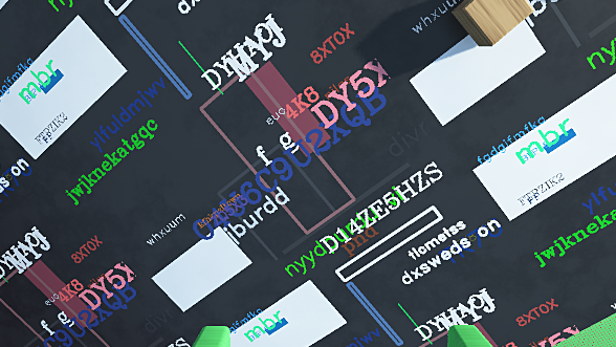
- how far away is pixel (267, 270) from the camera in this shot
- Roughly 461 millimeters from the viewpoint.
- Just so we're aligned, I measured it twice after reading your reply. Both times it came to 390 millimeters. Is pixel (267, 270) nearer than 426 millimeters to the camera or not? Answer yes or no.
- Yes.
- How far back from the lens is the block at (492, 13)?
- The camera is 281 millimeters from the block at (492, 13).
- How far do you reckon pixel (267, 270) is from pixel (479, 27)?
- I get 264 millimeters.
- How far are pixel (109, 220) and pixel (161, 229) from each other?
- I get 50 millimeters.
